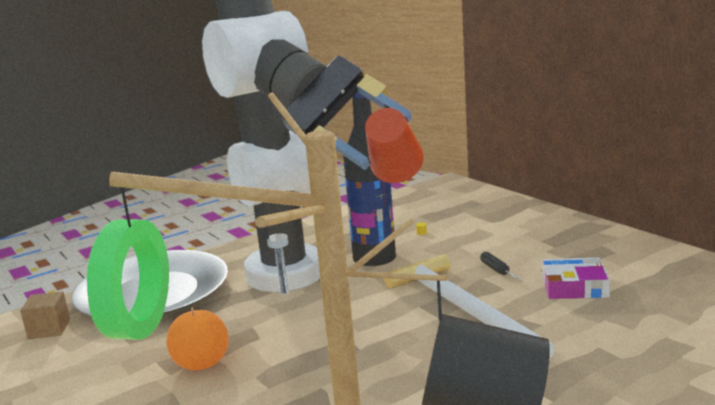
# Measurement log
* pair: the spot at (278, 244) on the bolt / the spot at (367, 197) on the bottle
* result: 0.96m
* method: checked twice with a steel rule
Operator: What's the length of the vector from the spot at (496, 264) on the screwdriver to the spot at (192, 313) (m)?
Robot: 0.646
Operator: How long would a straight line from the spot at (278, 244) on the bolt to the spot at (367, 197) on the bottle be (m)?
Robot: 0.96
